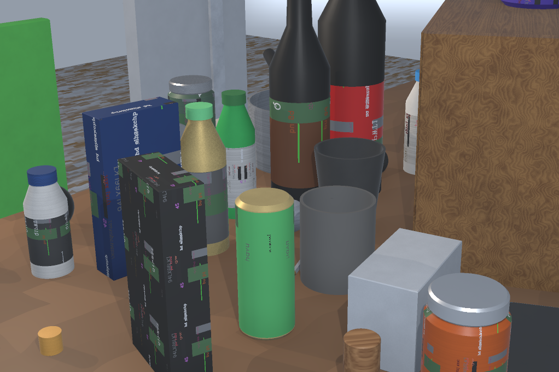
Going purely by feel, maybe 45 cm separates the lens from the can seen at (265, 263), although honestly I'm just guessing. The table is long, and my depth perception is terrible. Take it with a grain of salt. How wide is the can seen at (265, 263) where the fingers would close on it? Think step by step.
Depth ≈ 71.9 cm
Opposite edges: (237, 264), (294, 263)
Apparent span = √((294 − 237)² + (264 − 263)²) = 57 px
Focal length ≈ 800 px
True span = depth × apparent span / focal length = 71.9 × 57 / 800 = 5.1 cm
